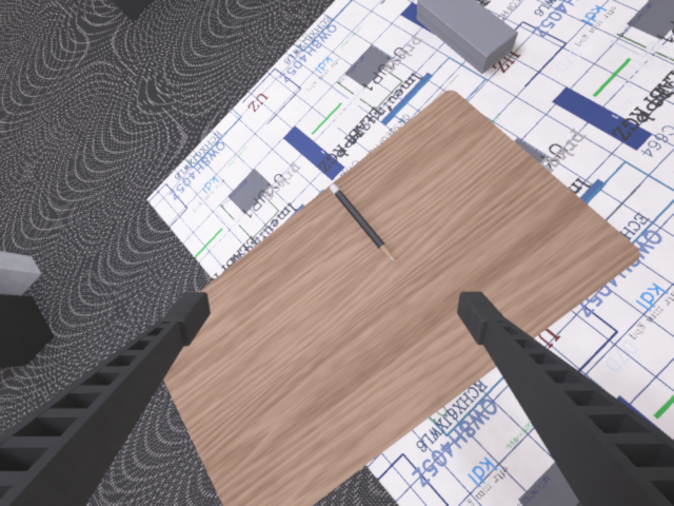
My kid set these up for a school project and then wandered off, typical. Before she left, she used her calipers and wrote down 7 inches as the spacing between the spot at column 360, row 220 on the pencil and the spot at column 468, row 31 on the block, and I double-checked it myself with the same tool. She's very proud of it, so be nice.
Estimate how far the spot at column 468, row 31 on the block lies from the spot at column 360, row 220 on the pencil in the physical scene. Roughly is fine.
7 inches
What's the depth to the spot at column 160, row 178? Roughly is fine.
39 inches
